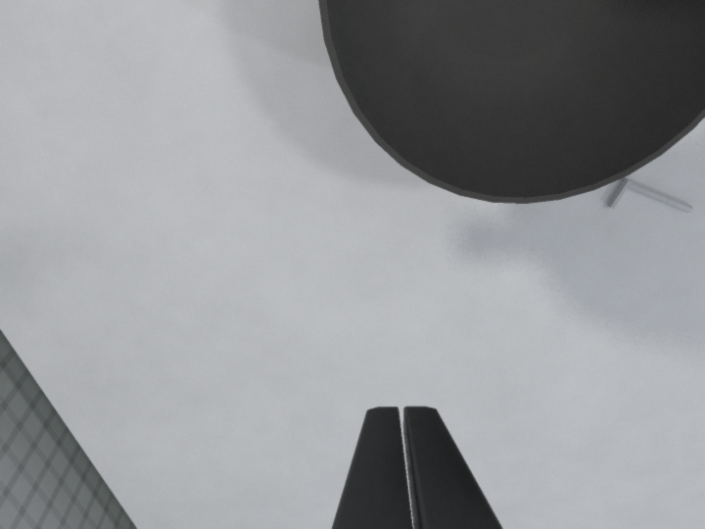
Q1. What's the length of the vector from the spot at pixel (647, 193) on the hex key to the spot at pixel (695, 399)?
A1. approx. 17.5cm

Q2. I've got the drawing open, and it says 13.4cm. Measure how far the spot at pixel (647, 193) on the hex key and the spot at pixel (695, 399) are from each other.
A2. 13.4cm

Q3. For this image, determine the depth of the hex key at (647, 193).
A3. approx. 24.5cm

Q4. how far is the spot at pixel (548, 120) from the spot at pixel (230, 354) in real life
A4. approx. 18.1cm

